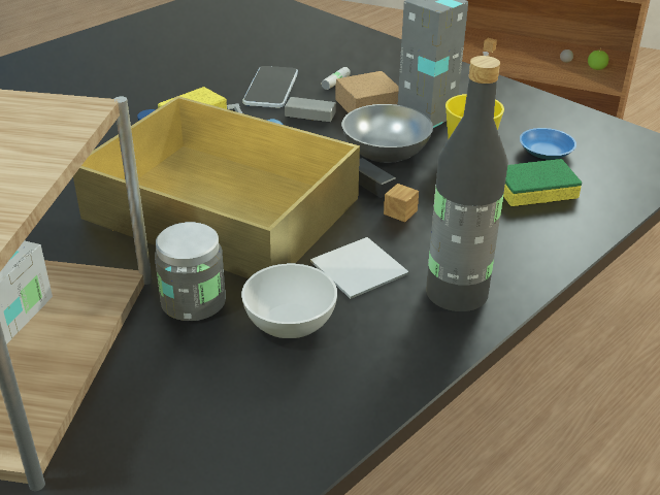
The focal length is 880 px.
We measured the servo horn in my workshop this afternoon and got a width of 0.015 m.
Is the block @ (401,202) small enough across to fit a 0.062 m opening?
yes
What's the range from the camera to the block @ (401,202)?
1.178 m
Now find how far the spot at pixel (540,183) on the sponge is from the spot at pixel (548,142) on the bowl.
0.165 m
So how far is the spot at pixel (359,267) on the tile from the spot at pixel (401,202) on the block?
0.128 m
